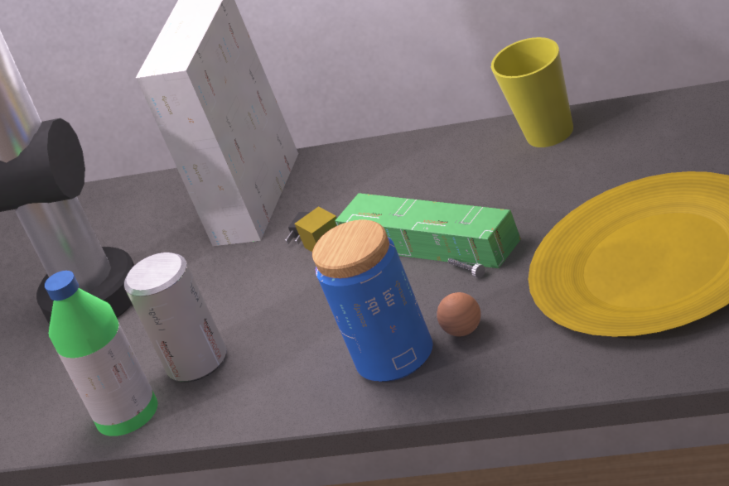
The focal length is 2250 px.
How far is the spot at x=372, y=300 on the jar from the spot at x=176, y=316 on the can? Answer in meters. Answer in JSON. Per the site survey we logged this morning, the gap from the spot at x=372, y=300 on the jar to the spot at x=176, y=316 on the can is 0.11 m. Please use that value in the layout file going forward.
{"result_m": 0.11}
